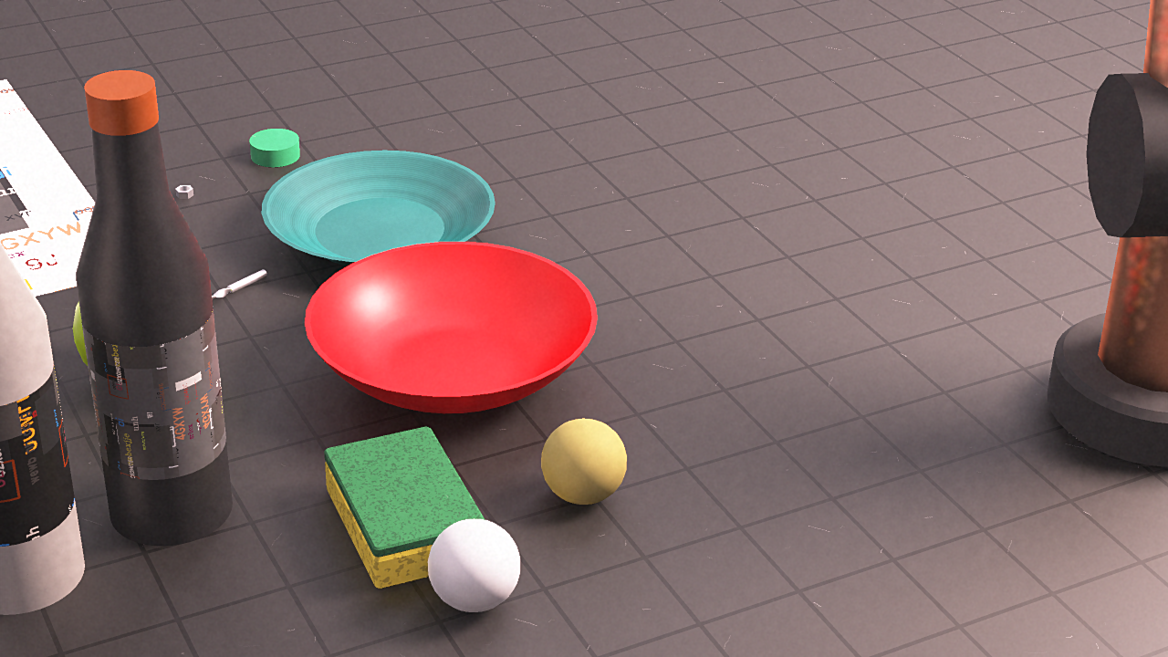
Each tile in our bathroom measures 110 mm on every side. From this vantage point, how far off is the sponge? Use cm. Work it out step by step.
True span ≈ 5.9 cm
Opposite edges: (347, 527), (456, 473)
Span in pixels = √((456 - 347)² + (527 - 473)²) = 122 px
Focal length ≈ 1950 px
Depth = focal length · true span / span in pixels = 1950 · 5.9 / 122 = 94.3 cm
